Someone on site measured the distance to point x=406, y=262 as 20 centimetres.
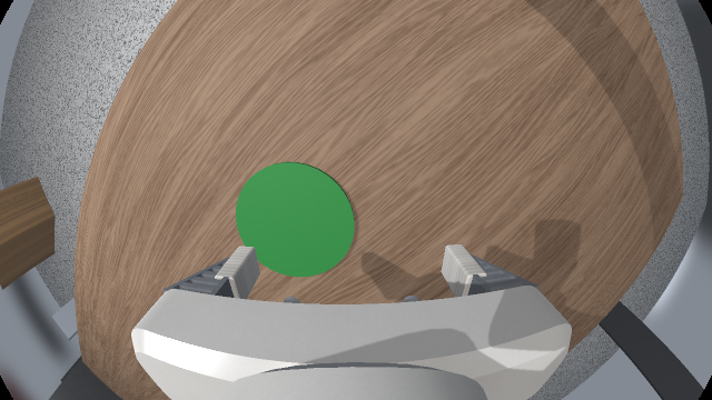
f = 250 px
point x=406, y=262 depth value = 20 centimetres
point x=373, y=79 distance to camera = 16 centimetres
